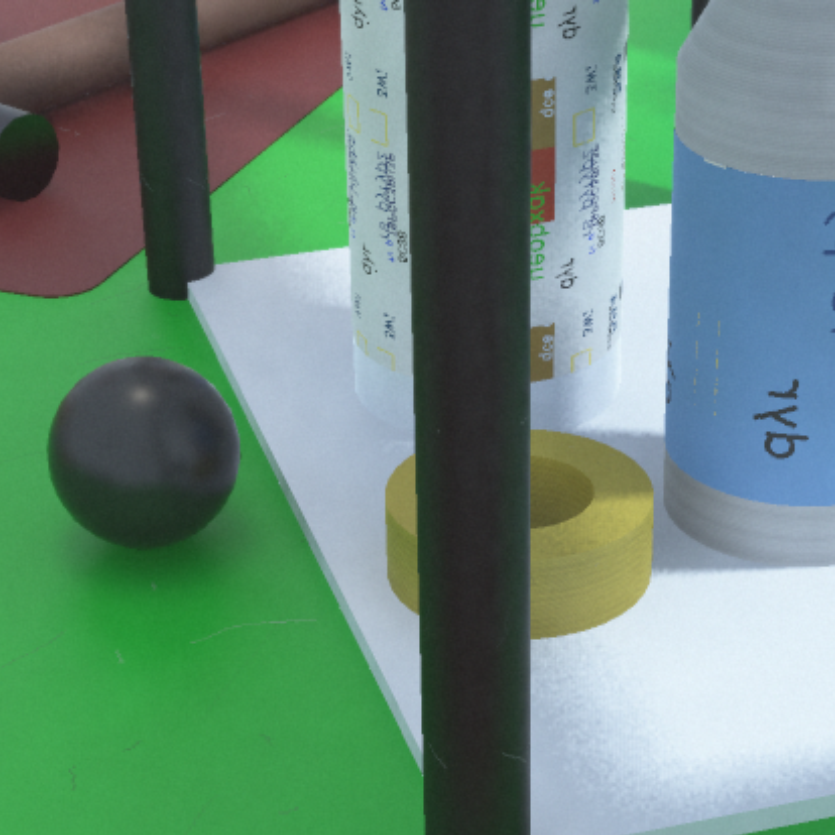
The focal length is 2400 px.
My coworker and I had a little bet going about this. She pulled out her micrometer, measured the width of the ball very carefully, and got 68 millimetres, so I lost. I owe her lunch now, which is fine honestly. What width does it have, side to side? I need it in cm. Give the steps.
True size: about 6.8 cm (given)
There's nothing to calculate: the width is 6.8 cm.
